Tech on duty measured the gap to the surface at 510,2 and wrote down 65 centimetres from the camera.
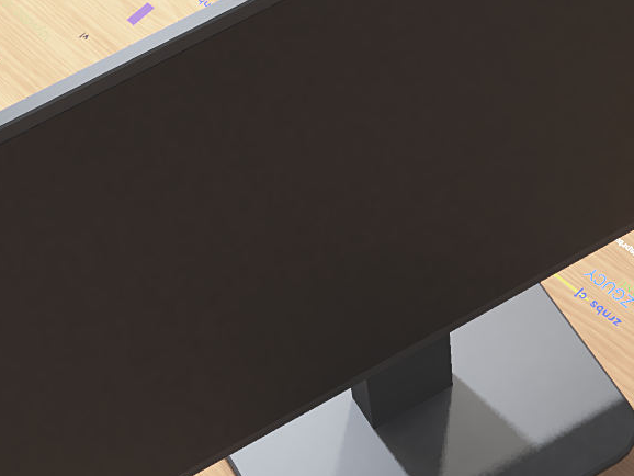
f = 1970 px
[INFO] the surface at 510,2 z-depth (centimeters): 65
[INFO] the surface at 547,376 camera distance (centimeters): 88.2
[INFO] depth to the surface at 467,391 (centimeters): 88.2
